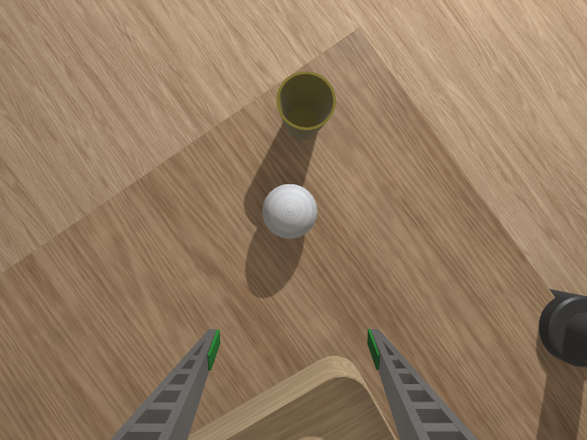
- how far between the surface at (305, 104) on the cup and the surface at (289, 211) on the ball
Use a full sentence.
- The surface at (305, 104) on the cup and the surface at (289, 211) on the ball are 155 millimeters apart.
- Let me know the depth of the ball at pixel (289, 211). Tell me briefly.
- The ball at pixel (289, 211) sits 394 millimeters from the camera.
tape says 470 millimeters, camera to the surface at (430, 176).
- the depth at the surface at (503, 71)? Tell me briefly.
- The depth at the surface at (503, 71) is 1145 millimeters.
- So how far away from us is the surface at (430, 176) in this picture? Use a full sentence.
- The surface at (430, 176) has a depth from the camera of 470 millimeters.
